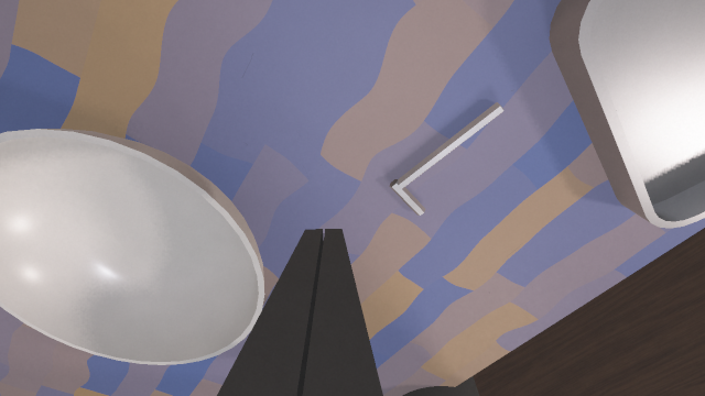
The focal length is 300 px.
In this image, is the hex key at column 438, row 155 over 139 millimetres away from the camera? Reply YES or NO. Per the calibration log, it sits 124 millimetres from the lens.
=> NO
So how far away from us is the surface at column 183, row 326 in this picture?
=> Around 155 millimetres
